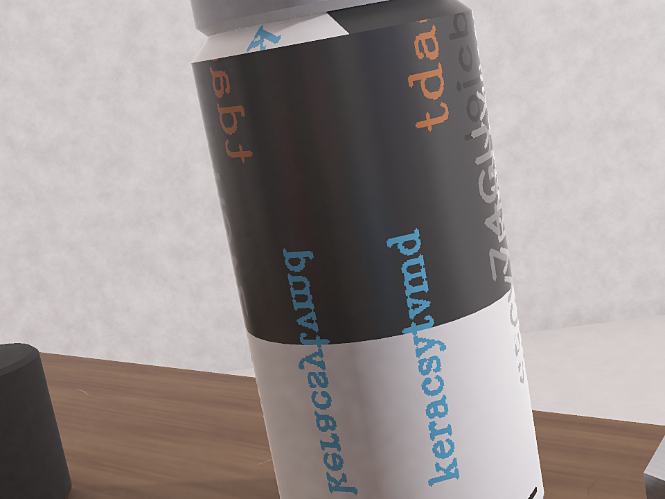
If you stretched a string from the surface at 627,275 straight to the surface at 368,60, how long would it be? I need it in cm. 310.1
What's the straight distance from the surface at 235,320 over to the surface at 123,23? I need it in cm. 100.5
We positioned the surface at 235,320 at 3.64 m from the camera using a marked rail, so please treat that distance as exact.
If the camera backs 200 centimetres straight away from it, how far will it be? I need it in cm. 564
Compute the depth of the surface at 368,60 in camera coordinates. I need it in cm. 21.5
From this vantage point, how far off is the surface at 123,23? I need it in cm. 345
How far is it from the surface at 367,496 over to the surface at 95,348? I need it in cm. 361.9
